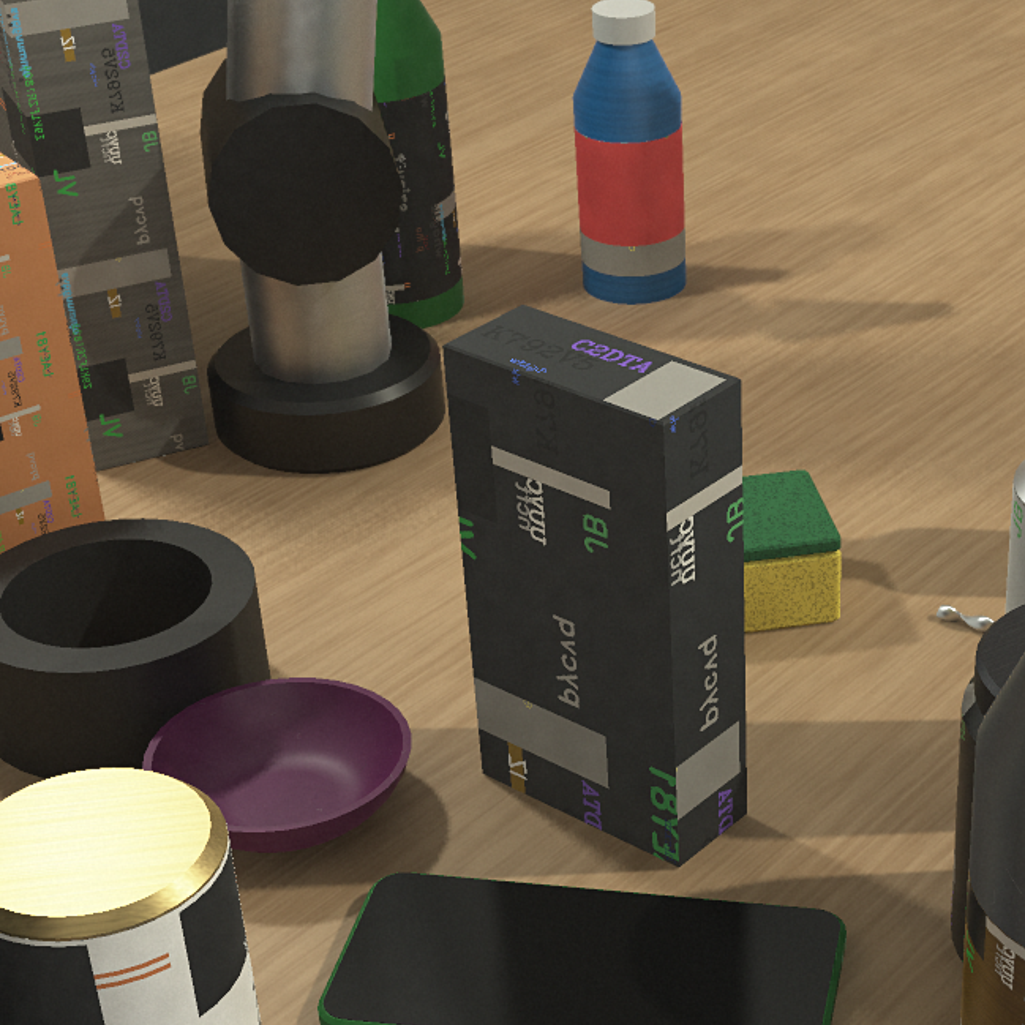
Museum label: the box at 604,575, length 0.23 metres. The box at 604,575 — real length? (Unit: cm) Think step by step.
True size = 23.0 cm (from the question)
So the length is 23.0 cm.
